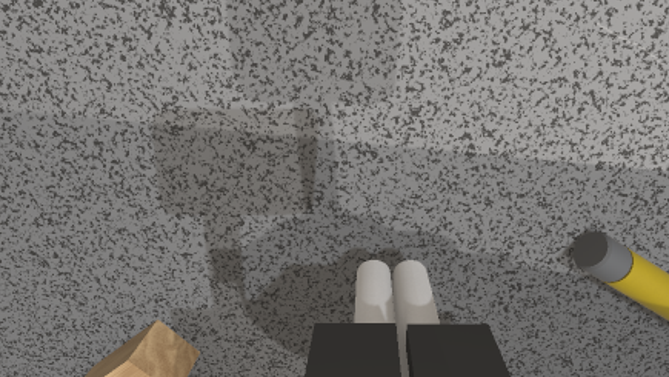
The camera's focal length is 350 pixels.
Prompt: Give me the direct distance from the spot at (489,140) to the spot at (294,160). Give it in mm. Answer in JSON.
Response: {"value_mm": 81}

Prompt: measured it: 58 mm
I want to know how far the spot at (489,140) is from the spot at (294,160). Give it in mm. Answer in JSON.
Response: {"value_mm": 58}

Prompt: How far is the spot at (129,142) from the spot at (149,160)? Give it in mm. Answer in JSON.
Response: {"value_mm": 8}

